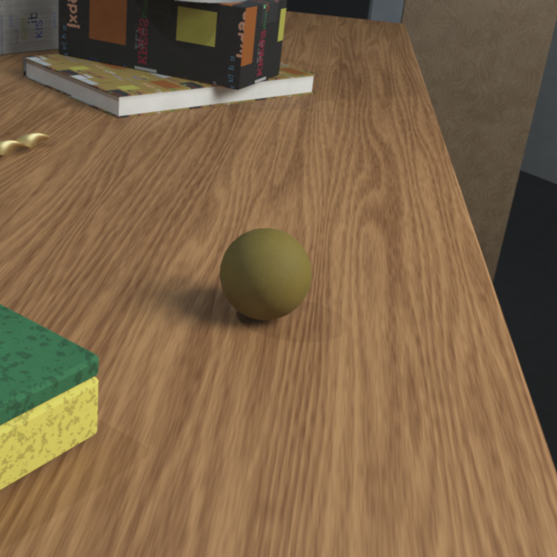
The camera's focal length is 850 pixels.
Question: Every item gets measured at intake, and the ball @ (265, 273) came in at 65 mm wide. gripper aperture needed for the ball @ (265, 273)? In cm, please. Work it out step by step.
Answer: Physical size = 6.5 cm, as given
No estimate is needed, so the answer is 6.5 cm.
